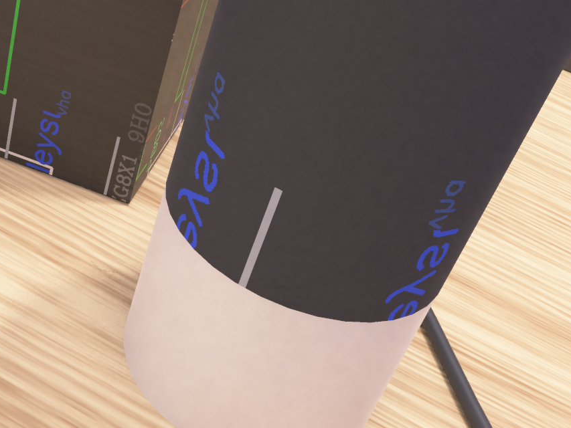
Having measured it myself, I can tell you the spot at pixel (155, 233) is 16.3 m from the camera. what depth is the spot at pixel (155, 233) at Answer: It looks closer to 16.3 centimeters, so I'd double-check that 16.3 m.
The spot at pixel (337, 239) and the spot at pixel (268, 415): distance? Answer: ~4.3 centimeters
